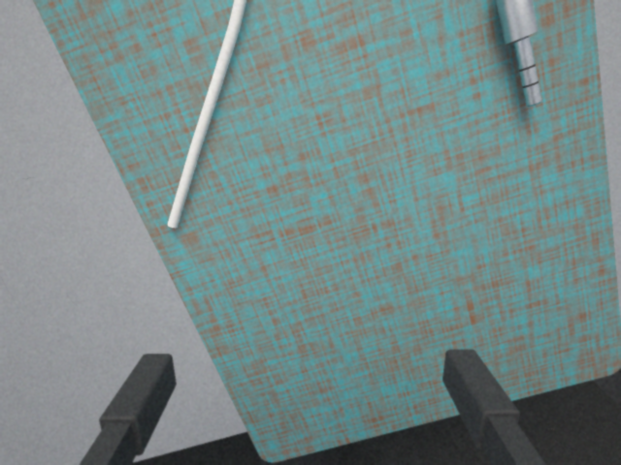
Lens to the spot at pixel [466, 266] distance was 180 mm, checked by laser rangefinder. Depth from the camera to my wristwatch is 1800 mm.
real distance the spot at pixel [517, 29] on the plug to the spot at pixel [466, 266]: 105 mm
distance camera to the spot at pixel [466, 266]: 180 mm
